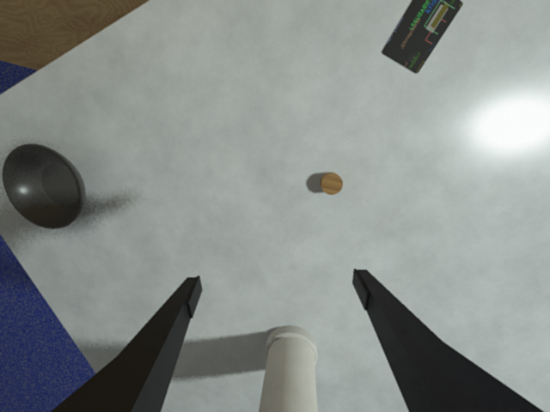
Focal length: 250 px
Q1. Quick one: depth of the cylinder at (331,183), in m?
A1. About 0.338 m from the camera.

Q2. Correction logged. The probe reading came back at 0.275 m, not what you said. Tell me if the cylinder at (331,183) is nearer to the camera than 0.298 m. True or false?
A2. true

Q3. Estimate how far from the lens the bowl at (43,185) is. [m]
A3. It's 0.332 m away.

